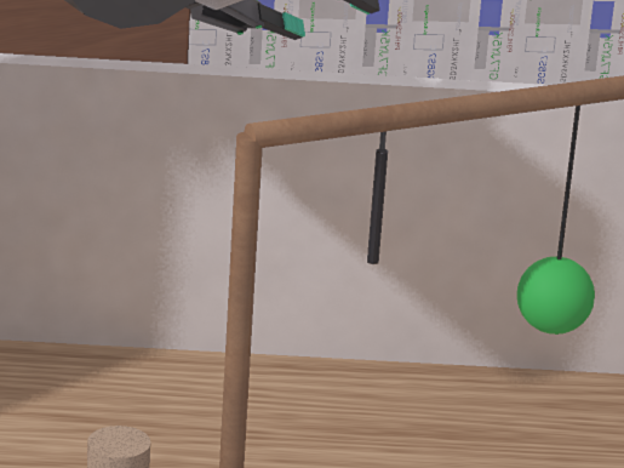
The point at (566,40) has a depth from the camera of 361.1 centimetres.
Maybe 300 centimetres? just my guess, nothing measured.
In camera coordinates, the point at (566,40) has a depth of 361.1 centimetres.
